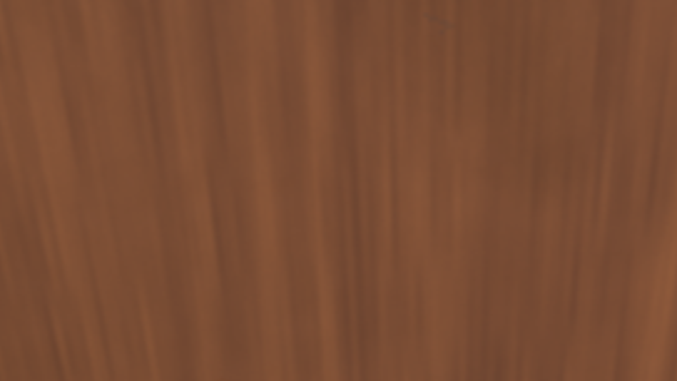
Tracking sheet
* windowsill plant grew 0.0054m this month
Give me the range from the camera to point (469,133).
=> ~0.145m
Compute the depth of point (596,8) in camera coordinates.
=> ~0.139m
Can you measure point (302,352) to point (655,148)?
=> ~0.057m
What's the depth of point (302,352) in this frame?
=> ~0.159m
